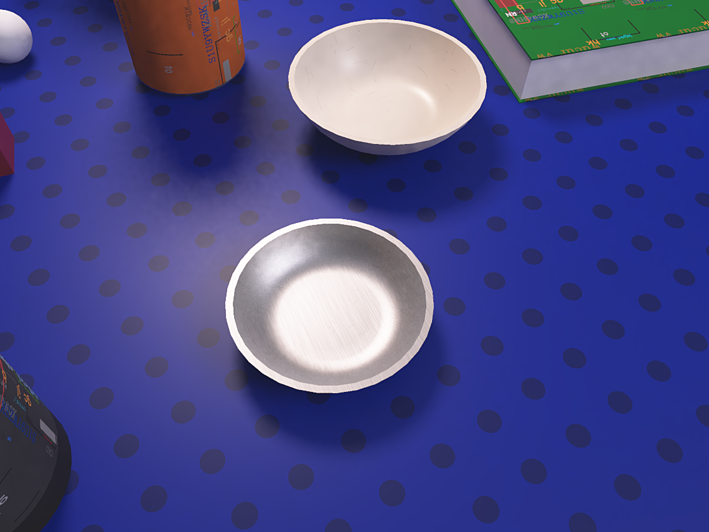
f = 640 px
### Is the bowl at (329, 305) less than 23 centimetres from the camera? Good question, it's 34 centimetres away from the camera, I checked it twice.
no

